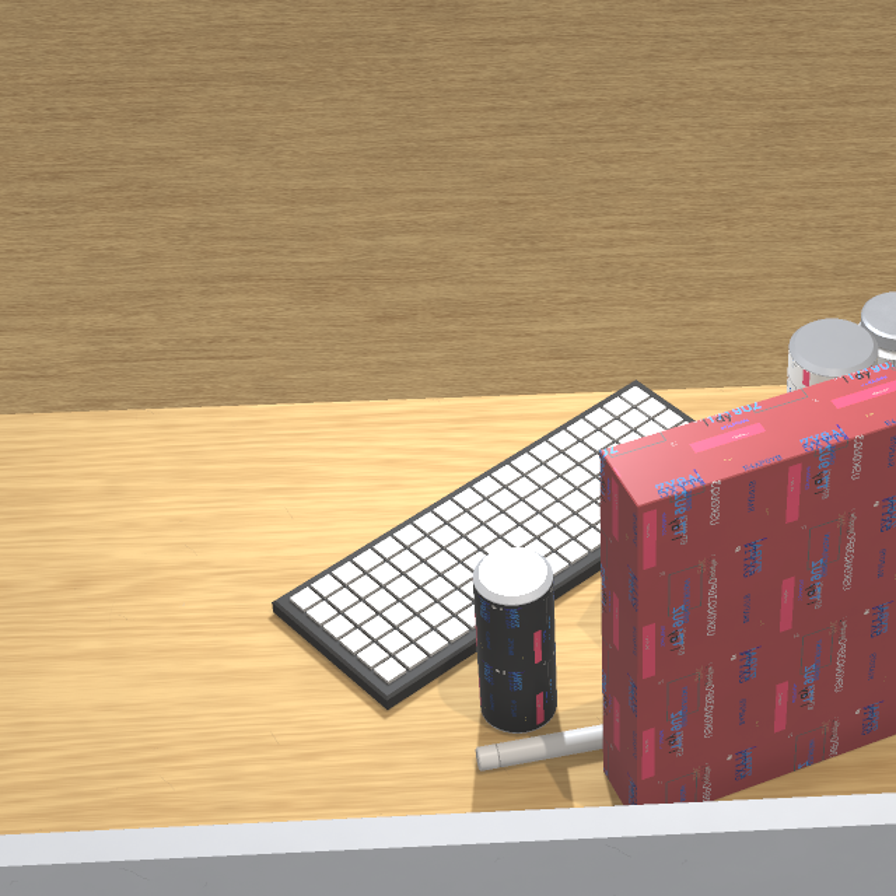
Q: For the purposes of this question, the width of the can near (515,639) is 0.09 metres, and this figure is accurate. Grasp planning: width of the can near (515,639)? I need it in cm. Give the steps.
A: Actual span ≈ 9.0 cm (from the question)
No estimate is needed, so the answer is 9.0 cm.
